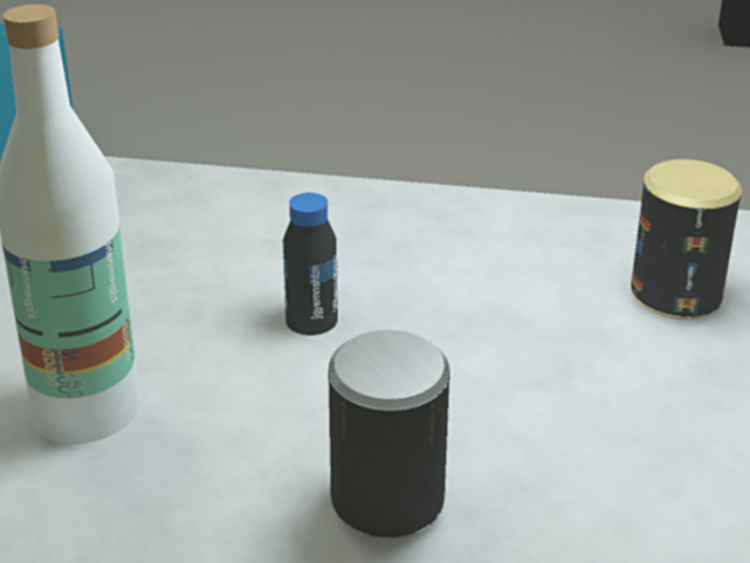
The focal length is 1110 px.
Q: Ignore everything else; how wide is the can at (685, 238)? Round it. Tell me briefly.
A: Measured across, the can at (685, 238) comes to 0.07 m.
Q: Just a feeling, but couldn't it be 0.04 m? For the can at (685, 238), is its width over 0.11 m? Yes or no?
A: no
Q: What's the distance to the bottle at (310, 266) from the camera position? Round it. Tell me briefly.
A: In camera coordinates, the bottle at (310, 266) has a depth of 0.85 m.
